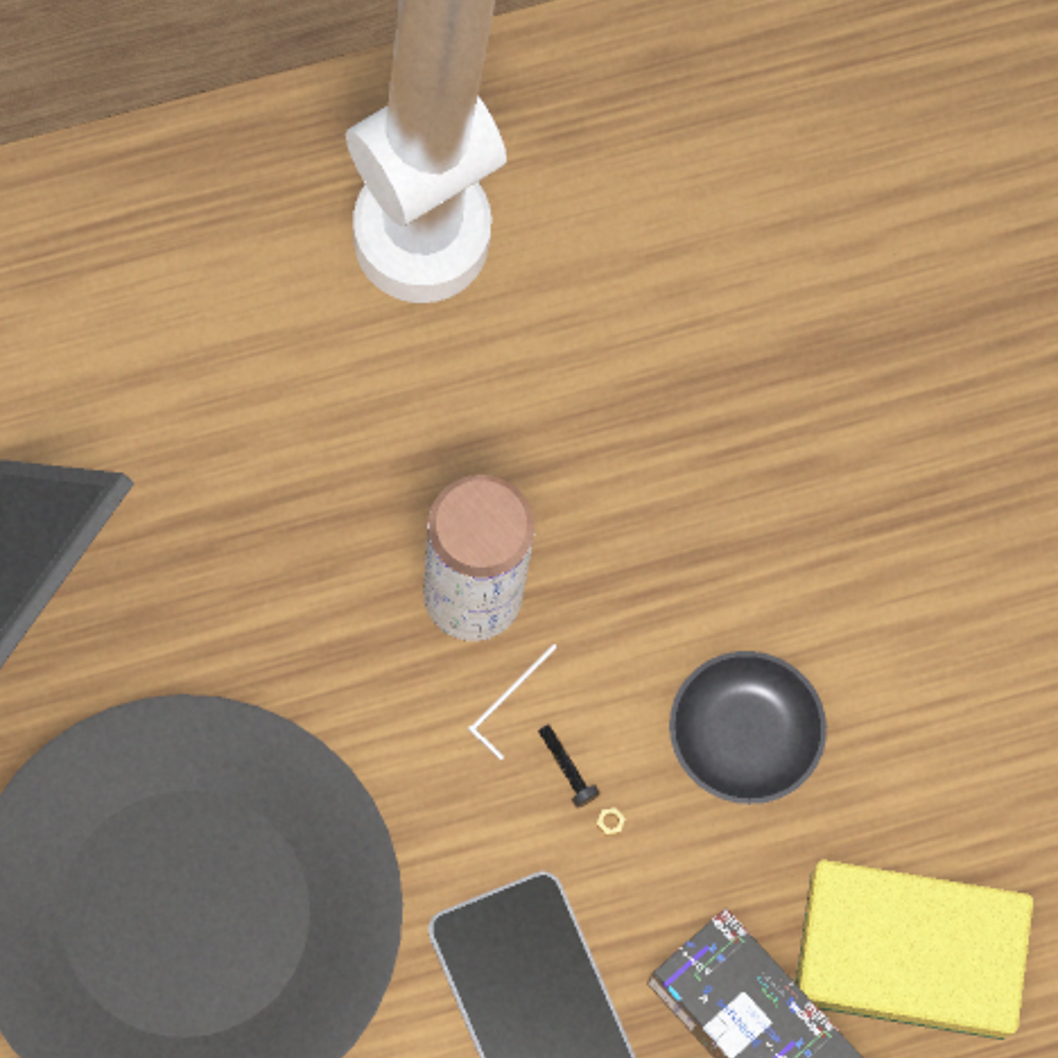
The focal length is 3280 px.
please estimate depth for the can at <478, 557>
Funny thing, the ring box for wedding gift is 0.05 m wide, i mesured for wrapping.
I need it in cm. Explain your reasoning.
Real size ≈ 5.0 cm
Edges: (426, 551), (527, 564)
Apparent size = √((527 - 426)² + (564 - 551)²) = 102 px
Depth = focal length · real size / apparent size = 3280 · 5.0 / 102 = 160.8 cm
